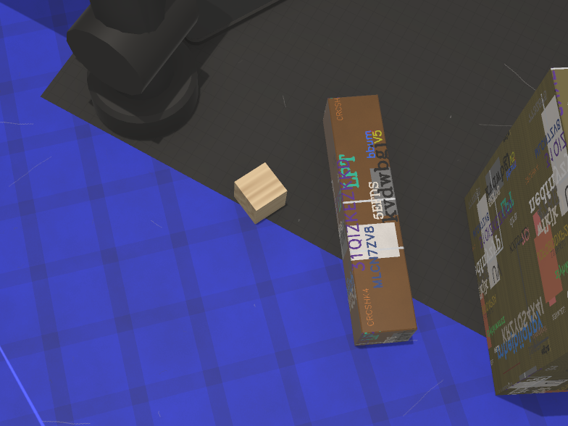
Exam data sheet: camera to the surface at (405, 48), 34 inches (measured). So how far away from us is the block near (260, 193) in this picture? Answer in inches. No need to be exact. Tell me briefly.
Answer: The z-distance from the camera to the block near (260, 193) is 30 inches.
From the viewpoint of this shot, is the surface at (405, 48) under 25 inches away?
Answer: No
